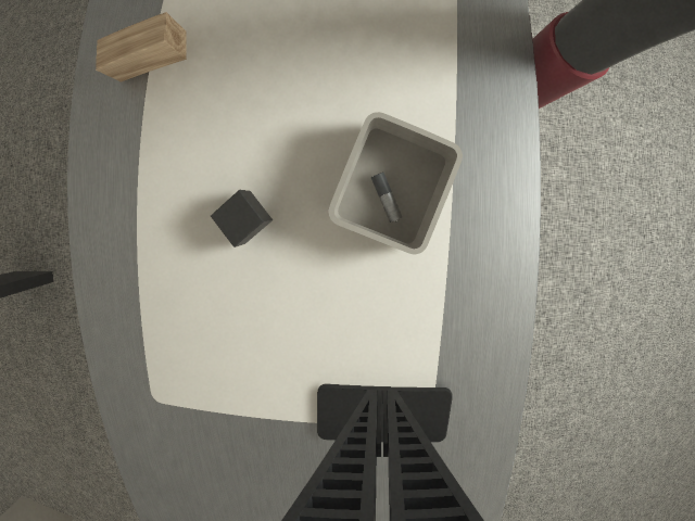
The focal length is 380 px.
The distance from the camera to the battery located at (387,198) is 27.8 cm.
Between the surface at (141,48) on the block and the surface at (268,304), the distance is 23.4 cm.
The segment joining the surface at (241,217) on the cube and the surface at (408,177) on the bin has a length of 12.8 cm.
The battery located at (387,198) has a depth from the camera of 27.8 cm.
